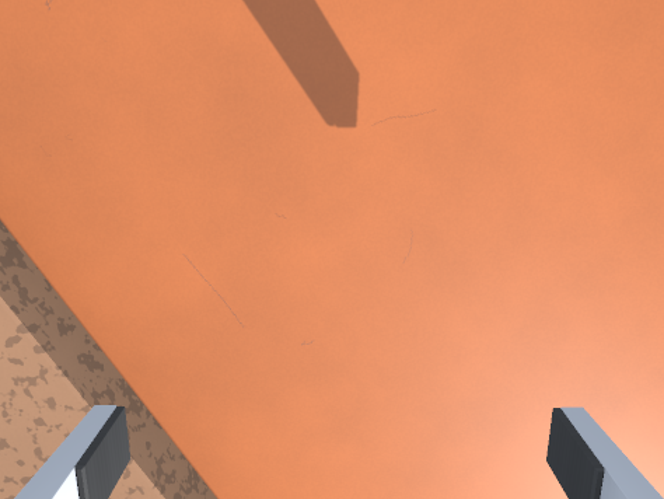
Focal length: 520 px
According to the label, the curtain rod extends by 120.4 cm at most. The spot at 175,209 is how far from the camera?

14.9 cm.

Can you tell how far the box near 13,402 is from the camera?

14.5 cm.

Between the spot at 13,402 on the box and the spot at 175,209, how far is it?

6.9 cm.

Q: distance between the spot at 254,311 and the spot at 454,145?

7.6 cm.

